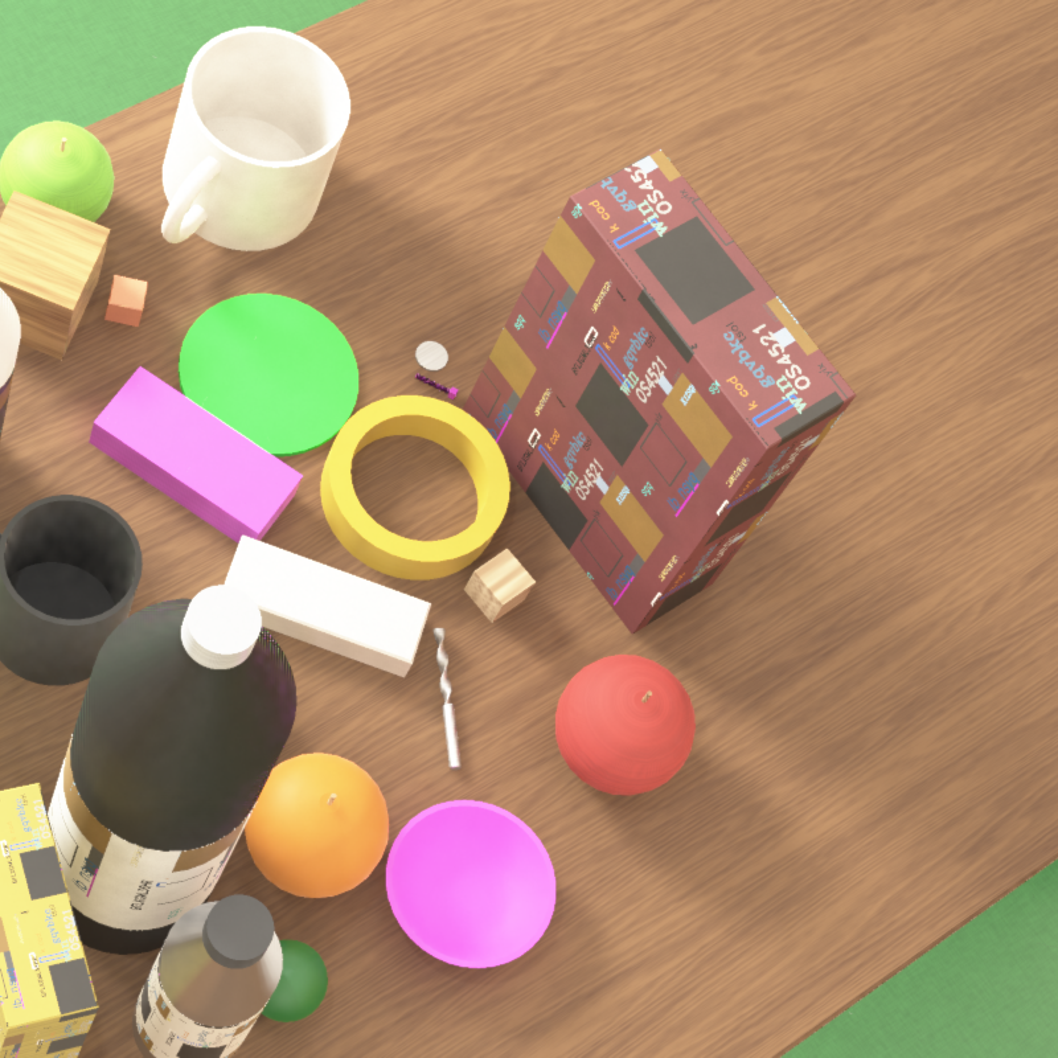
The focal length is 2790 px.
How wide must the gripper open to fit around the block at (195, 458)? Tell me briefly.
Probably around 0.05 m.

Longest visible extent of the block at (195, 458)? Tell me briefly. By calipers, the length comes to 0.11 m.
Based on your figure, 0.11 m.

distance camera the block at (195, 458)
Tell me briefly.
1.51 m from the camera.

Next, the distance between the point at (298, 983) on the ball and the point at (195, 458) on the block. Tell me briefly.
0.3 m

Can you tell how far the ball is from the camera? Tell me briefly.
The camera is 1.38 m from the ball.

